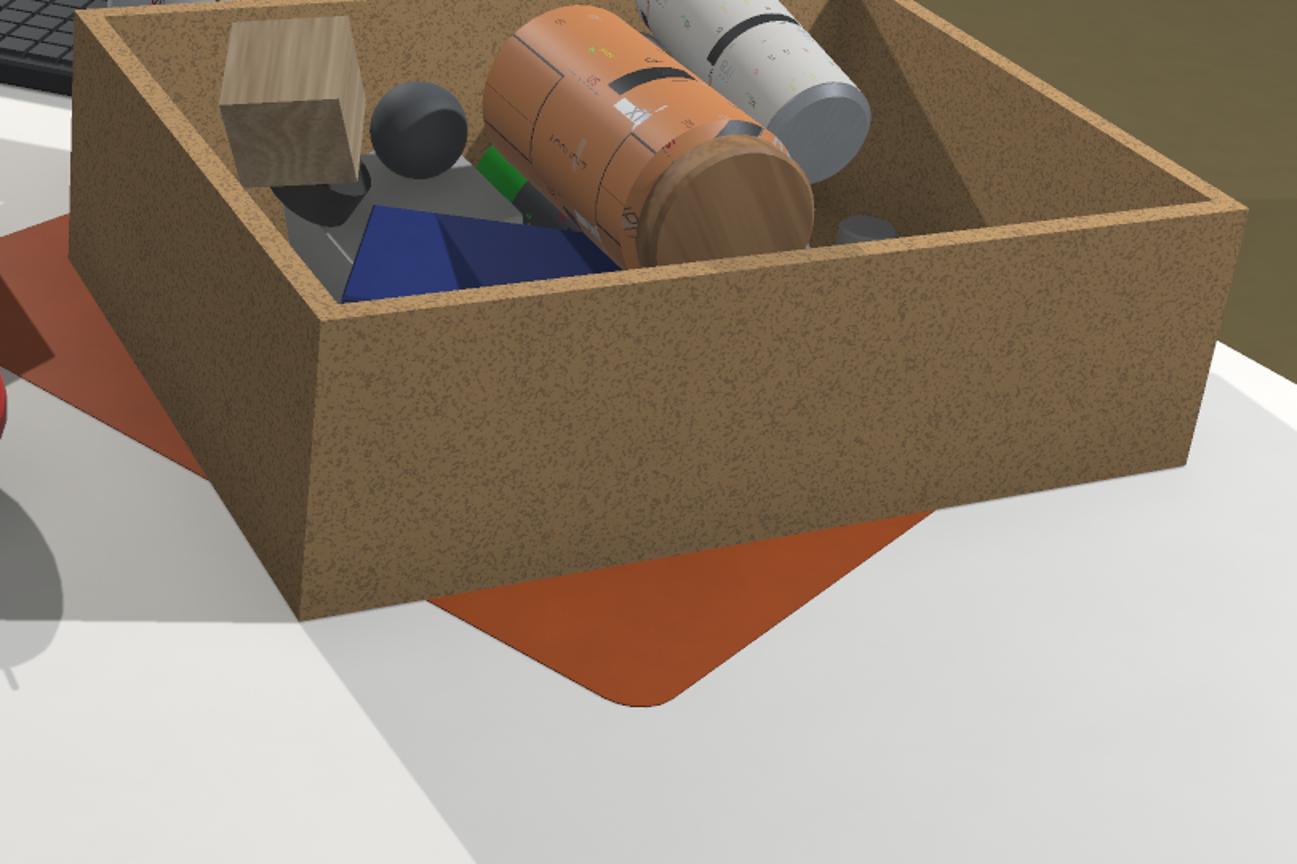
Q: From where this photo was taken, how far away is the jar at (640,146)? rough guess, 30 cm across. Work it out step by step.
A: Physical size: about 7.5 cm
Opposite edges: (587, 236), (704, 82)
Size in the image = sqrt((704 - 587)^2 + (236 - 82)^2) = 193 px
Focal length: about 2420 px
Distance = focal length * physical size / size in the image = 2420 * 7.5 / 193 = 94.0 cm
